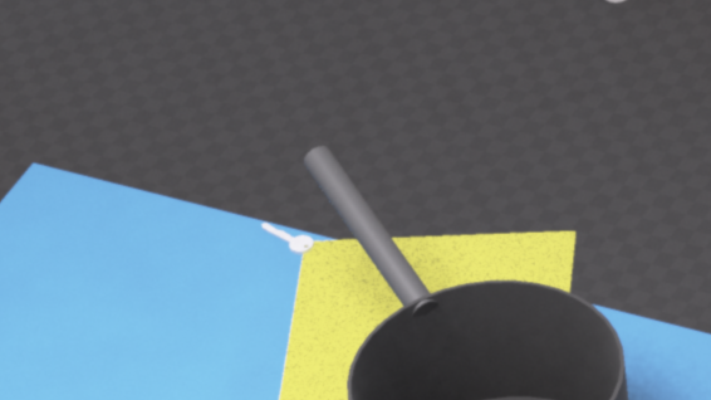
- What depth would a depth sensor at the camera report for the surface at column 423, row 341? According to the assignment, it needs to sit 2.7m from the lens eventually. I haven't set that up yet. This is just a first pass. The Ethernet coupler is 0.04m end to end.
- 3.63m
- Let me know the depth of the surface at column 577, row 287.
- 4.7m
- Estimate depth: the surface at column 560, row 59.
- 4.97m
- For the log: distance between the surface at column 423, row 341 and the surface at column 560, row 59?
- 1.37m
